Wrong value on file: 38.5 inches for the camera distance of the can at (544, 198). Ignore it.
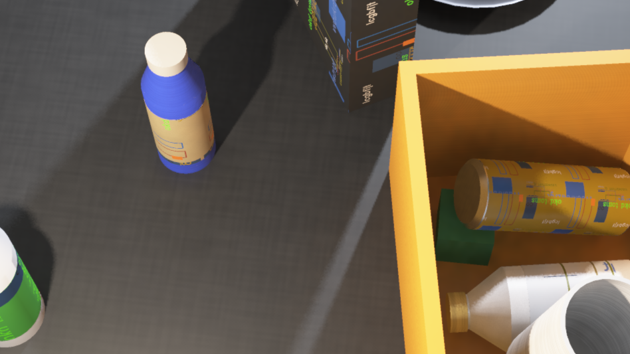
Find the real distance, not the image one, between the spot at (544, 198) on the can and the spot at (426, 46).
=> Approx. 8.6 inches
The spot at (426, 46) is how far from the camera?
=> Approx. 43.4 inches
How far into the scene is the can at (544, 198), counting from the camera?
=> Approx. 37.1 inches
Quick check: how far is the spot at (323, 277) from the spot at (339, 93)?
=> Approx. 6.6 inches
